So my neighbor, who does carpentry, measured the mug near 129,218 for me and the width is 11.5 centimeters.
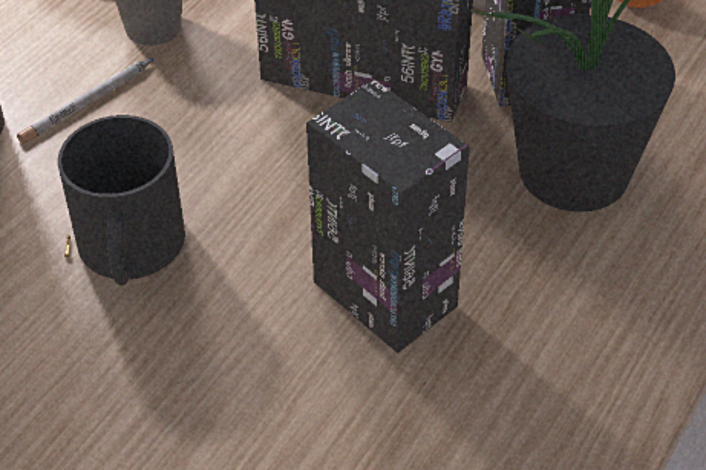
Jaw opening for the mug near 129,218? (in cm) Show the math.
Real size = 11.5 cm, as given
Answer: 11.5 cm
